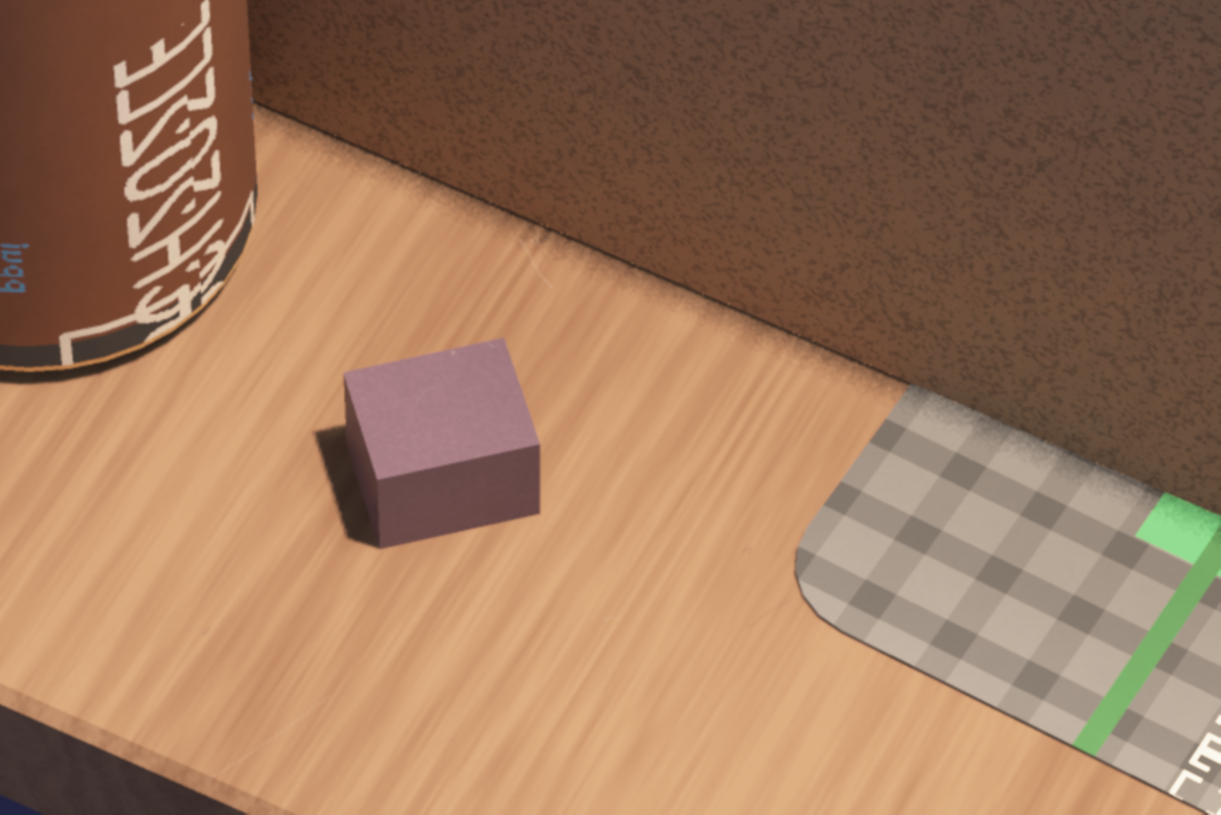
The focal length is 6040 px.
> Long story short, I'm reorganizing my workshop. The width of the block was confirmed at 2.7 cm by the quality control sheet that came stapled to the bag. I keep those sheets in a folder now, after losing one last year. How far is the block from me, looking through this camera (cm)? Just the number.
88
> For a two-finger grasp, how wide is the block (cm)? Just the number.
2.7
